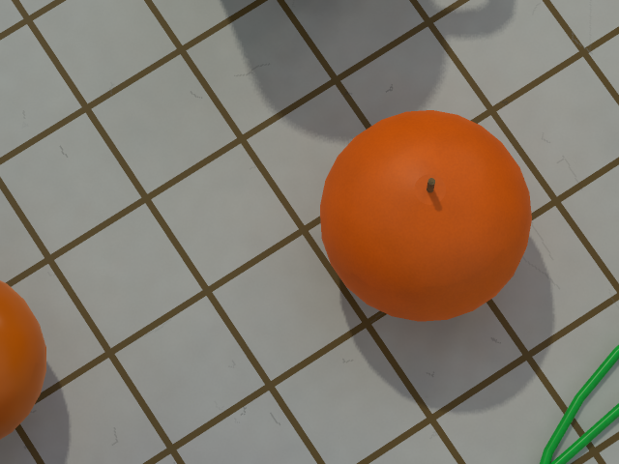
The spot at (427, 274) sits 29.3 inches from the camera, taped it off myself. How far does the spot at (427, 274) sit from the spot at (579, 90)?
4.9 inches.
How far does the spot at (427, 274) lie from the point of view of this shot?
29.3 inches.
